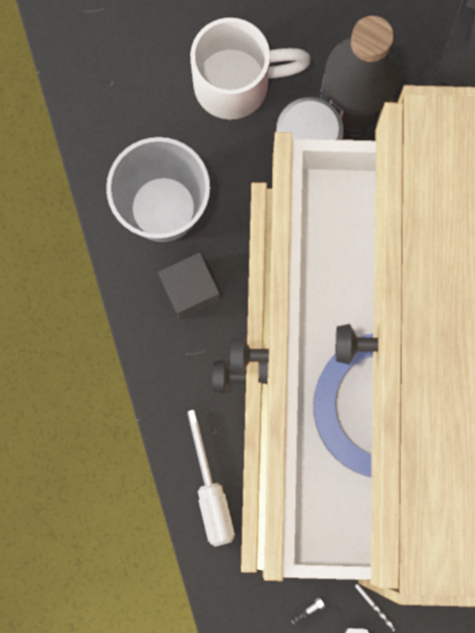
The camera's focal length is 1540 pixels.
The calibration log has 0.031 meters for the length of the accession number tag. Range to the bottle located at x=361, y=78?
About 1.187 meters
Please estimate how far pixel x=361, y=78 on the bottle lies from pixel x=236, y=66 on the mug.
About 0.205 meters
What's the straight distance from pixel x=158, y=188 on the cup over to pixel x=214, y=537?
About 0.305 meters
